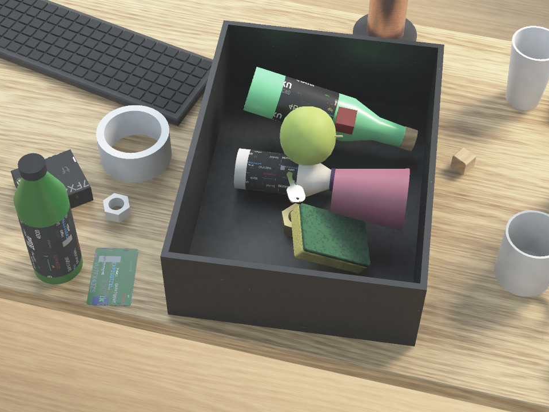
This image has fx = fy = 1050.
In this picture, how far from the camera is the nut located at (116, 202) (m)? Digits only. 1.38
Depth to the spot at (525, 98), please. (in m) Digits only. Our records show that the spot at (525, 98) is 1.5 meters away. 1.5
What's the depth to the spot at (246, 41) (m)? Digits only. 1.47
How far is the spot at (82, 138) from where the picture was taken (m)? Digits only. 1.48
